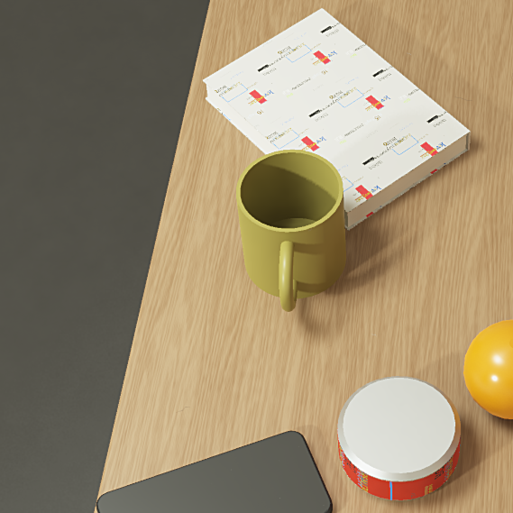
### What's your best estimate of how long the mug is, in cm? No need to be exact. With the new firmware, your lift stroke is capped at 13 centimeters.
12 centimeters

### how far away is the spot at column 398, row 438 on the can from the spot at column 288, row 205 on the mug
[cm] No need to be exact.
23 centimeters

